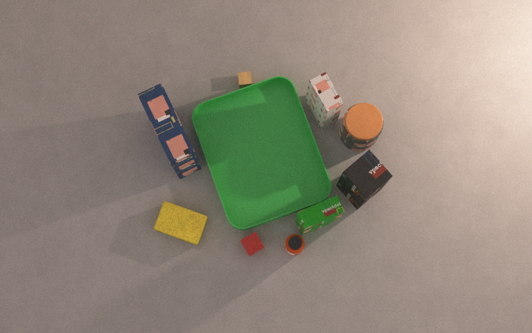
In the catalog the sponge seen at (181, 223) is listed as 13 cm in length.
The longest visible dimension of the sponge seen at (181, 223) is 13 cm.
